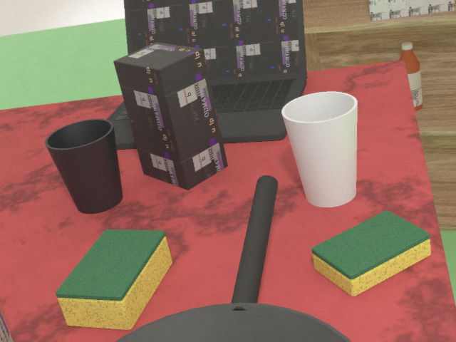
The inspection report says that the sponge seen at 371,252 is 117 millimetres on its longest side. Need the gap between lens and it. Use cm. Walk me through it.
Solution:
Actual span ≈ 11.7 cm (given)
Endpoints: (325, 275), (420, 228)
Span in the image = √((420 - 325)² + (275 - 228)²) = 106 px
Focal length ≈ 720 px
Distance from the camera = focal length × actual span / span in the image = 720 × 11.7 / 106 = 79.5 cm
